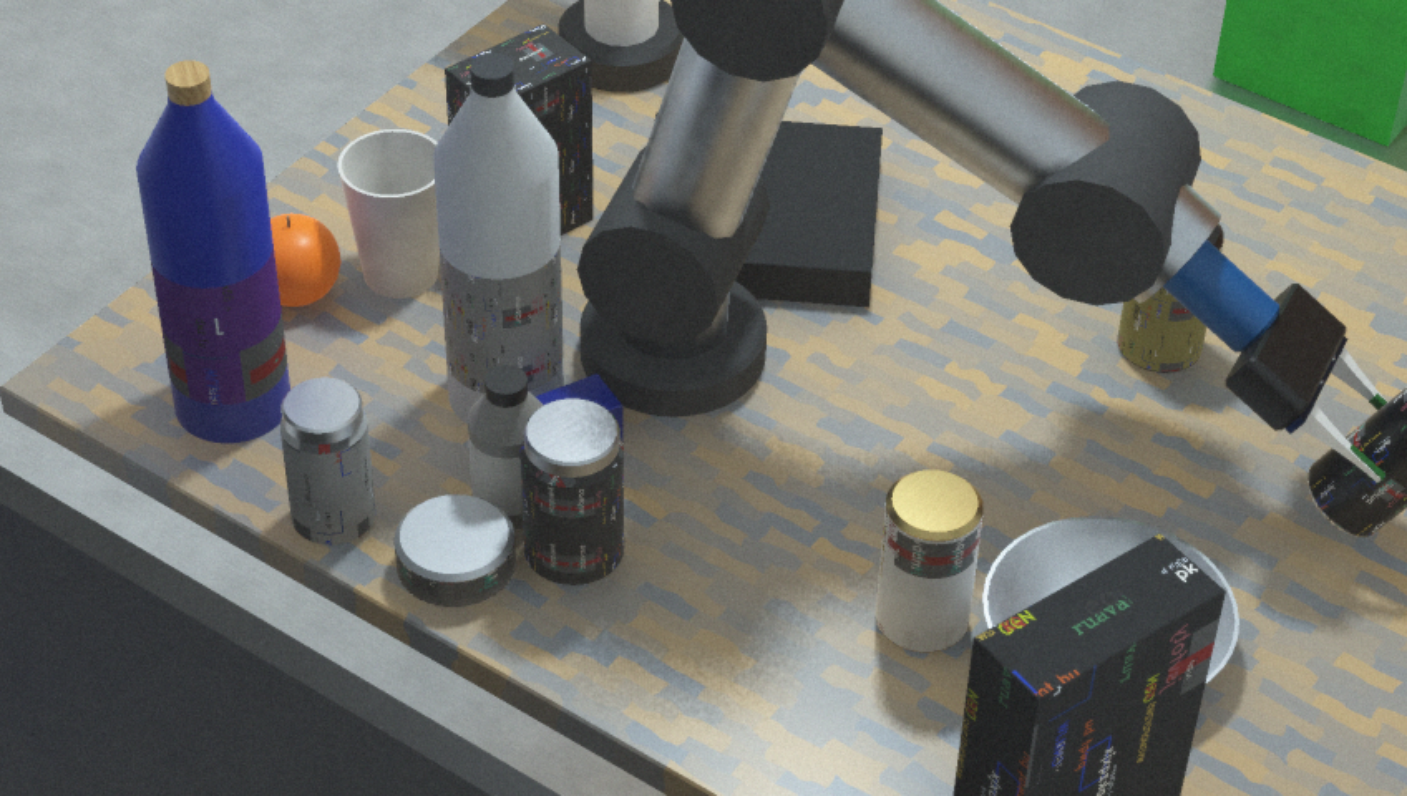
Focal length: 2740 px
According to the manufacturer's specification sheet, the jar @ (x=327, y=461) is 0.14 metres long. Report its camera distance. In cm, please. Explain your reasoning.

True size = 14.0 cm, as given
Edges: (319, 378), (335, 543)
Size in pixels = sqrt((335 - 319)^2 + (543 - 378)^2) = 166 px
Depth = focal length * true size / size in pixels = 2740 * 14.0 / 166 = 231.1 cm
